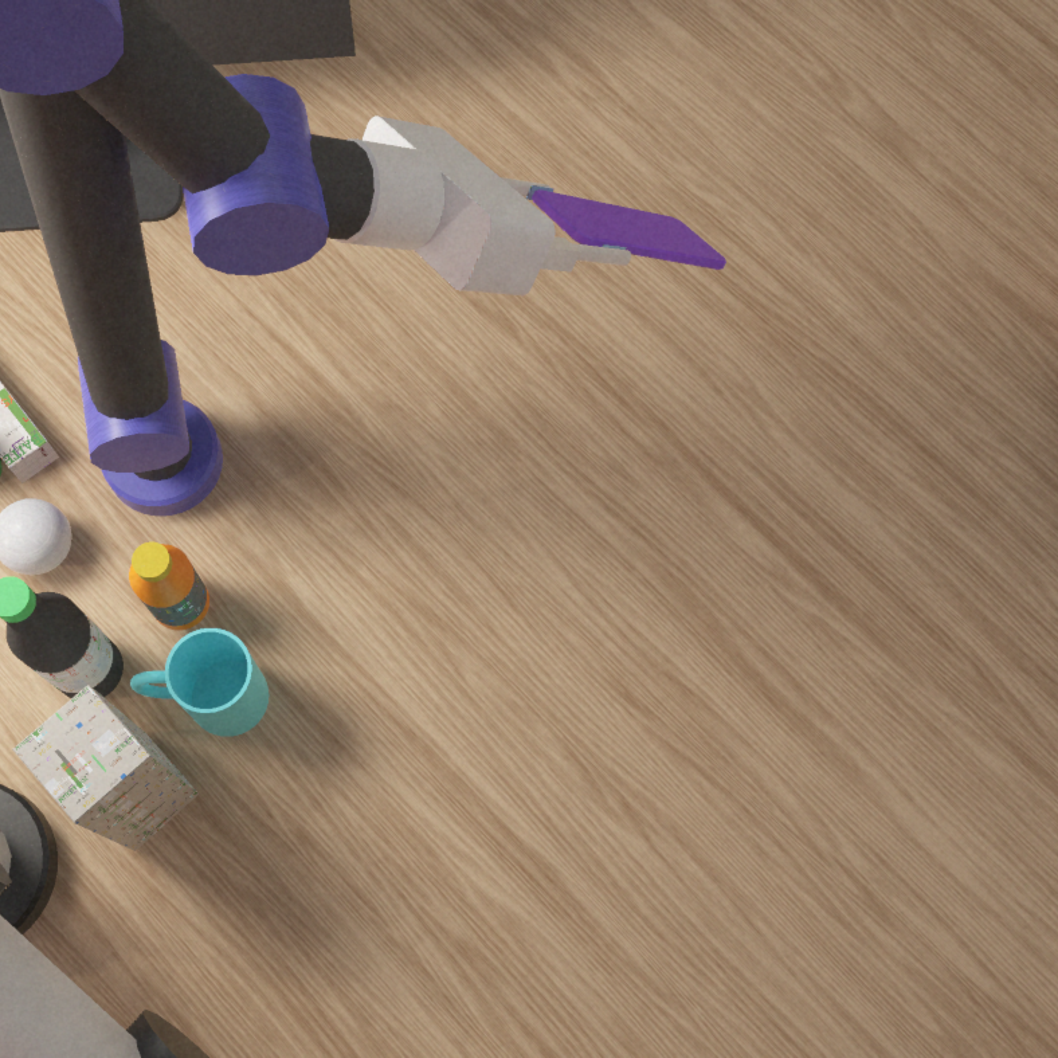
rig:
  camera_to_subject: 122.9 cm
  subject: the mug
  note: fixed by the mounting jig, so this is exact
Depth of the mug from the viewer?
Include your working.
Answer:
Distance ≈ 122.9 cm (from the question)
There's nothing to calculate: the depth is 122.9 cm.
